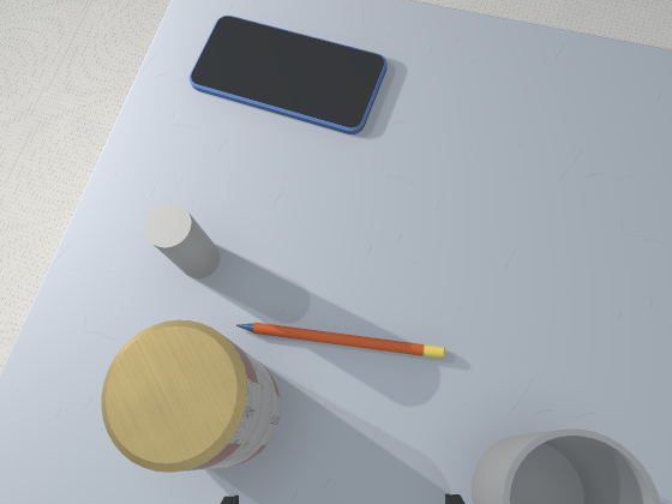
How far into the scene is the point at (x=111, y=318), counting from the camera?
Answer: ~424 mm
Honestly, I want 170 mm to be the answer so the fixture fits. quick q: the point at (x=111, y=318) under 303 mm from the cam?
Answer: no
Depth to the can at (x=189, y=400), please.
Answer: ~293 mm
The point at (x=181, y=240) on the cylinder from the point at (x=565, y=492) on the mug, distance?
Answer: ~276 mm
